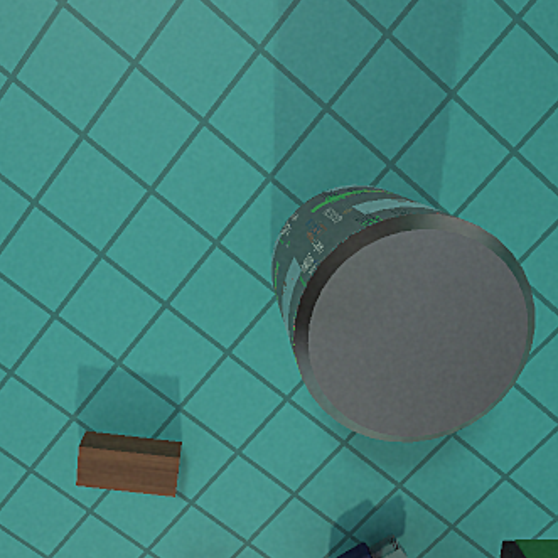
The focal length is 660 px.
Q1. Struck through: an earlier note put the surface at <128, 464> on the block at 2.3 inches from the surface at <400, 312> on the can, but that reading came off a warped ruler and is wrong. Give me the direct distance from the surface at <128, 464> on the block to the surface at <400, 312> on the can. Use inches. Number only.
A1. 6.7

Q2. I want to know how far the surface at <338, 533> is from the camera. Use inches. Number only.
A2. 13.5

